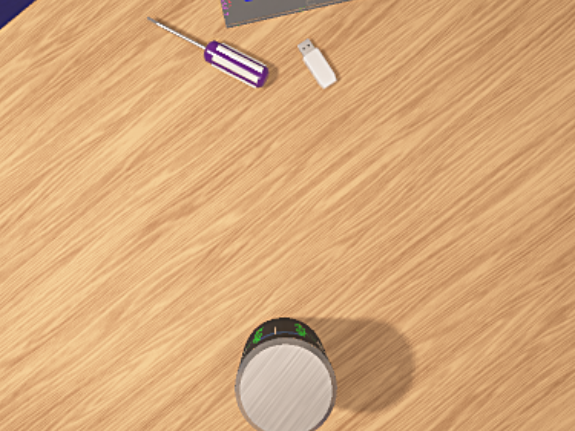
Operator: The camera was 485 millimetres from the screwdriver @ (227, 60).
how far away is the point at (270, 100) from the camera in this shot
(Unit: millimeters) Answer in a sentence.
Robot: Seen from the camera, the point at (270, 100) lies at a depth of 505 millimetres.
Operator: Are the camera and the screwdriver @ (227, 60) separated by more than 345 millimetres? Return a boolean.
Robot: True
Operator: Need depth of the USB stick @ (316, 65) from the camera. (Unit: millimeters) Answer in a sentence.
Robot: Relative to the camera, the USB stick @ (316, 65) sits at a depth of 498 millimetres.
